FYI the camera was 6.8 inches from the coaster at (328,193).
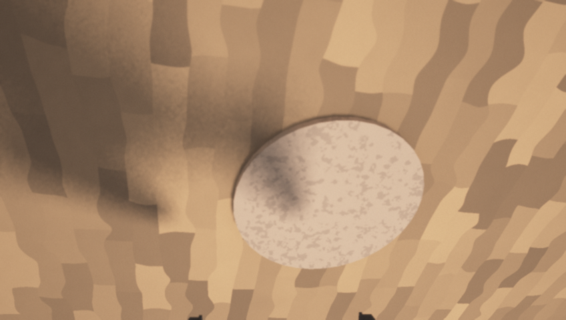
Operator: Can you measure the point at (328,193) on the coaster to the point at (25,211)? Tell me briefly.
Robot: Straight line: 5.8 inches.
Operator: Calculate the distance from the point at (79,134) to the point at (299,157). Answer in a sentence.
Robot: It comes to 3.8 inches.
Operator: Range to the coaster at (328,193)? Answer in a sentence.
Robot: The depth is 6.8 inches.
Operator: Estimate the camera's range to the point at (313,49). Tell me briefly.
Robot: 5.3 inches.
